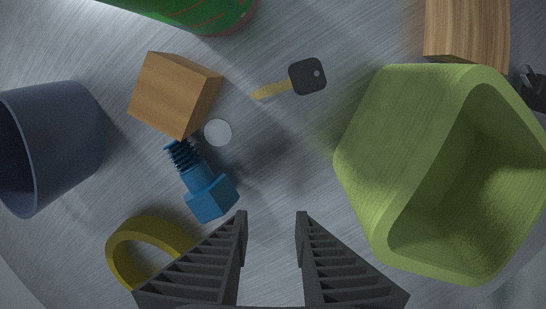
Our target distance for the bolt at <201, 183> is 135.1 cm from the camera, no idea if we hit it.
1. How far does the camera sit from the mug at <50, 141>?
10.9 cm
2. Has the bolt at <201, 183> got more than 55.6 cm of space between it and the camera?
no
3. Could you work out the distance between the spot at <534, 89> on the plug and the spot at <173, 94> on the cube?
26.6 cm
